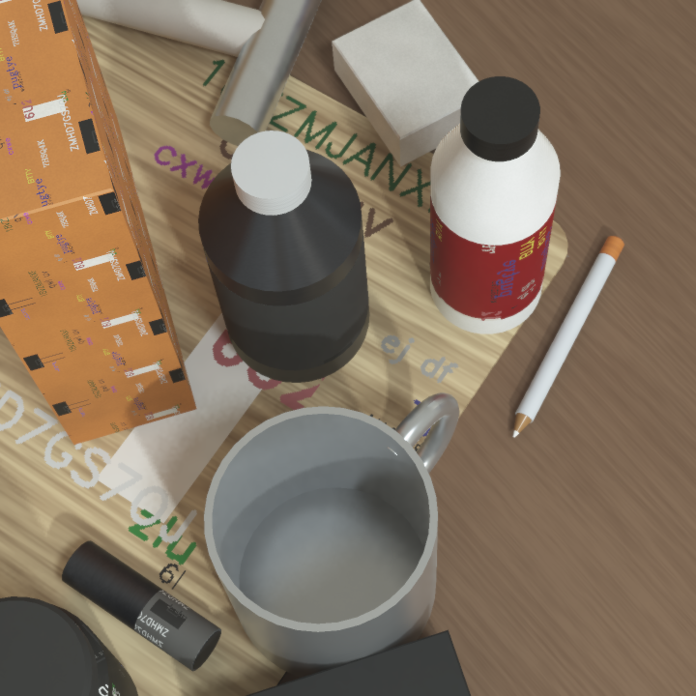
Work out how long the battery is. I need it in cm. About 7.2 cm.
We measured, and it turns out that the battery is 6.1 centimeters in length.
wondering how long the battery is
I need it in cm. 6.1 cm.
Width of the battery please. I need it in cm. About 1.7 cm.
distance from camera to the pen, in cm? About 58.5 cm.
